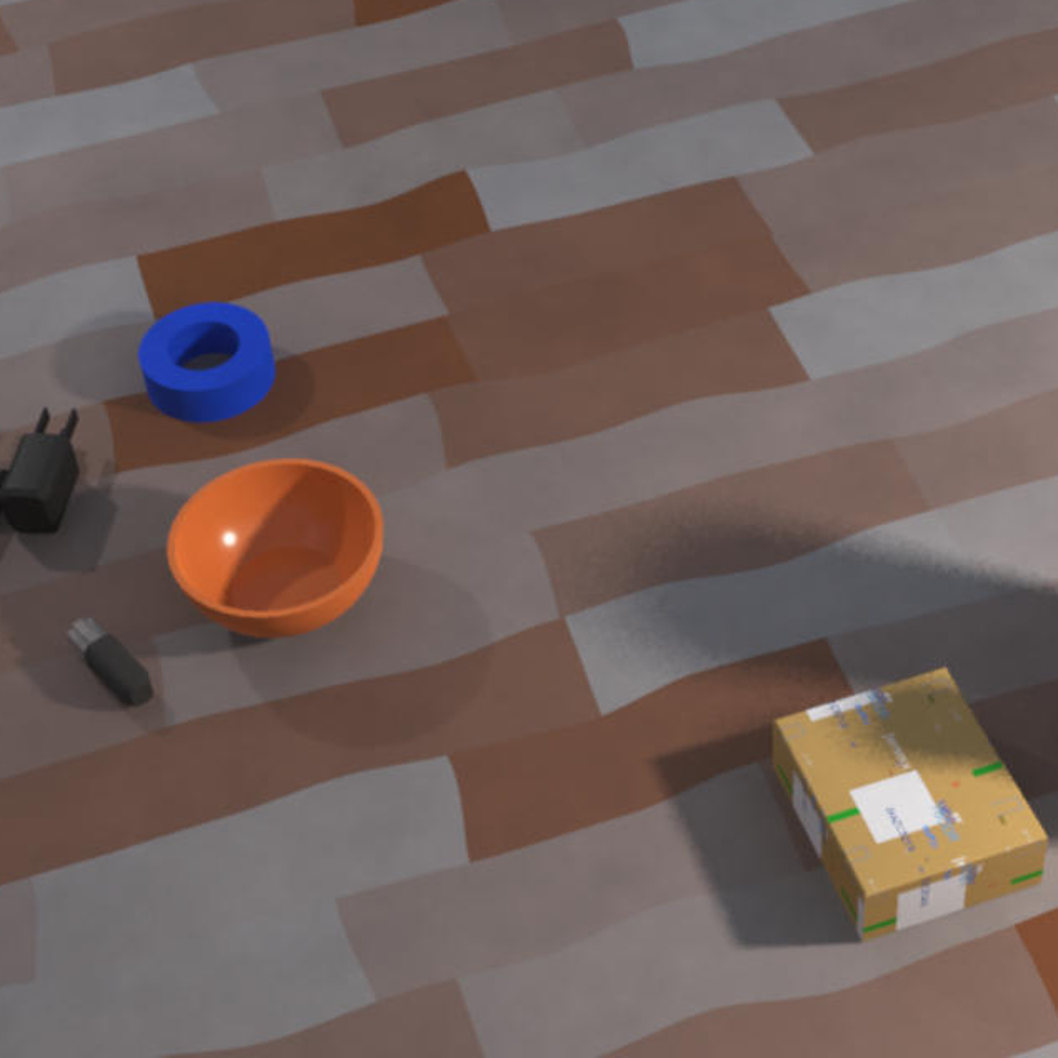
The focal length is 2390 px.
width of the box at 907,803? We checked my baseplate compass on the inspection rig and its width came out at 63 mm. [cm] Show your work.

Distance ~ 84.8 cm
Edge pixels: (815, 848), (997, 755)
Apparent span = sqrt((997 - 815)**2 + (848 - 755)**2) = 204 px
Actual span = distance * apparent span / focal length = 84.8 * 204 / 2390 = 7.2 cm
